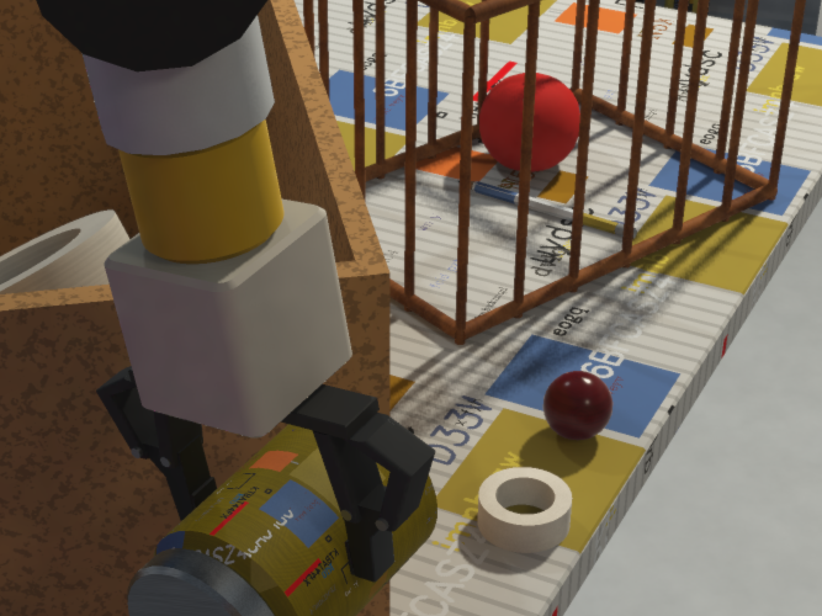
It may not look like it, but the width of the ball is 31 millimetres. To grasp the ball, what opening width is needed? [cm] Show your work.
True span = 3.1 cm (from the question)
So the width is 3.1 cm.
